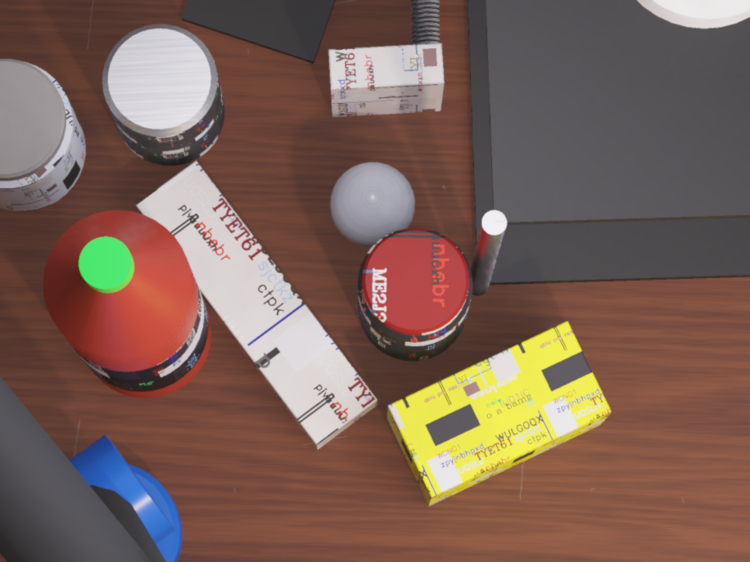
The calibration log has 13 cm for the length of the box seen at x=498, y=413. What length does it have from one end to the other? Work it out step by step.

Real size = 13.0 cm (your figure)
So the length is 13.0 cm.
